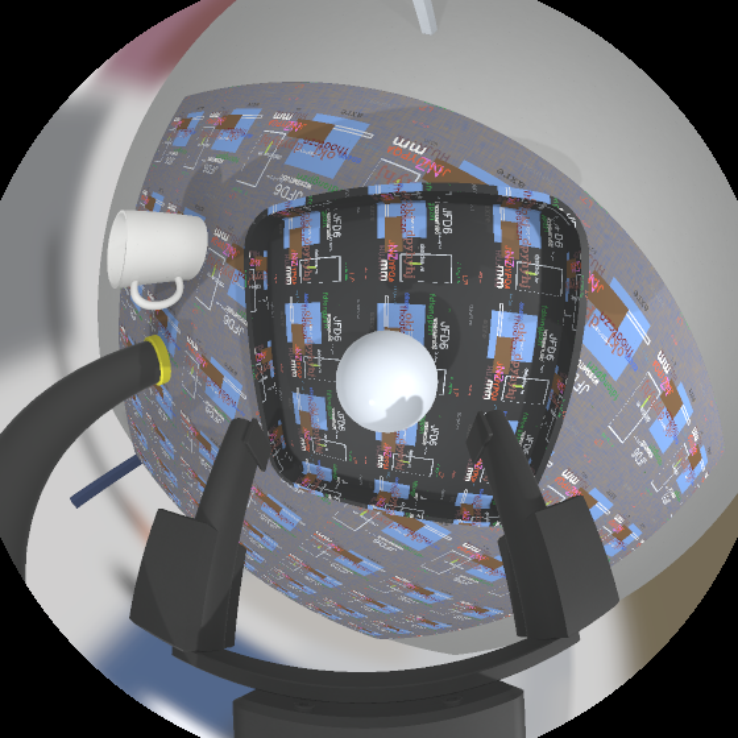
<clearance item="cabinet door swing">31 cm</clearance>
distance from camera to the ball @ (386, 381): 14.3 cm
